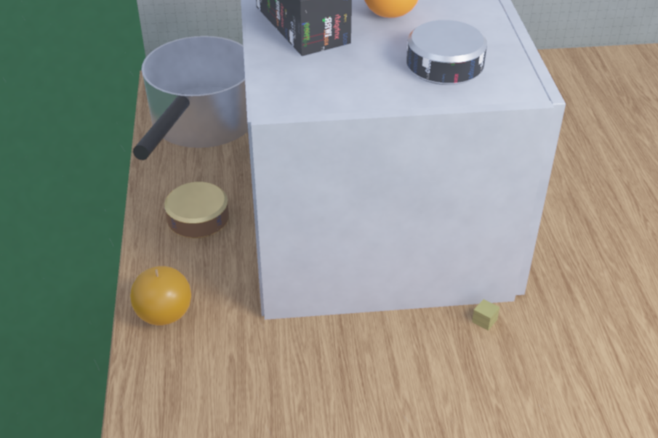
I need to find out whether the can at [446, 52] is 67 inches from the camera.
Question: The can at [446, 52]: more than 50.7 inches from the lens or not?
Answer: no

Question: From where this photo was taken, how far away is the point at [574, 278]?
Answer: 44.6 inches or so.

